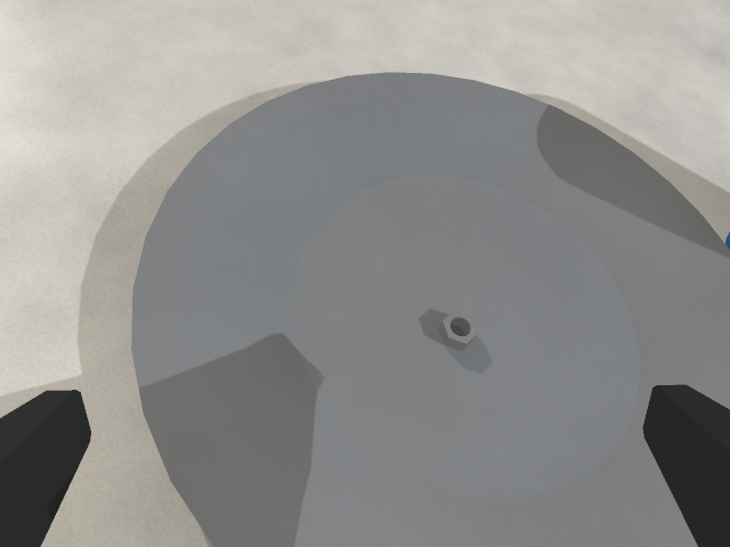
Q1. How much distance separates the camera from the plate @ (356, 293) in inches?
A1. 6.9 inches.

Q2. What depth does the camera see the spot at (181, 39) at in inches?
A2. 8.9 inches.

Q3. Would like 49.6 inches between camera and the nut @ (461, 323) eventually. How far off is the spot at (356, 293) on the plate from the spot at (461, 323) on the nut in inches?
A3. 1.3 inches.

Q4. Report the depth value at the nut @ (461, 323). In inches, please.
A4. 6.8 inches.

